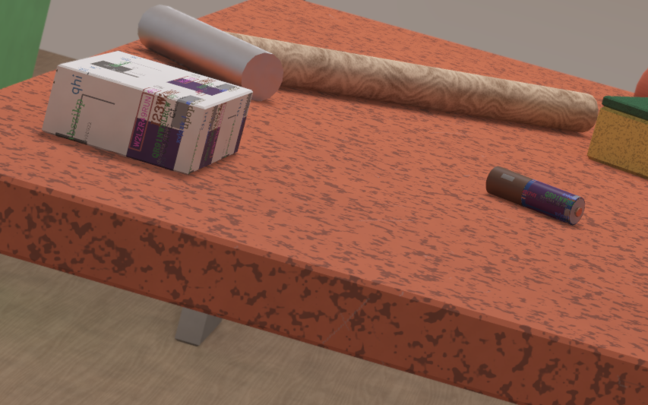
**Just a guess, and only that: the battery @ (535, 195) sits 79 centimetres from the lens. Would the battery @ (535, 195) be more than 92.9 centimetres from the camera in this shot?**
yes

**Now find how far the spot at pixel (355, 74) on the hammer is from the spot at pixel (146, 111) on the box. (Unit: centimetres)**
35.7

